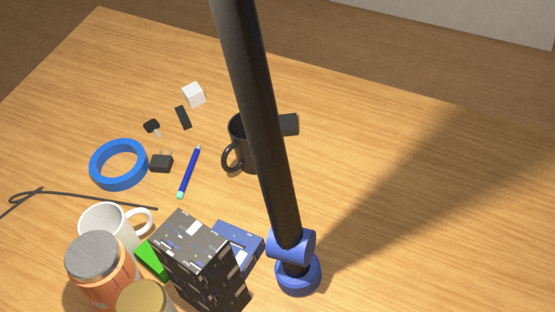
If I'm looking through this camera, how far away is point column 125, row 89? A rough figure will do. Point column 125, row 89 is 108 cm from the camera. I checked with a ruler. 108 cm, as you mentioned.
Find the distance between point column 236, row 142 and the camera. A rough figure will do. 88 cm.
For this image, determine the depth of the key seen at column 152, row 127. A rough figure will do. The depth is 101 cm.
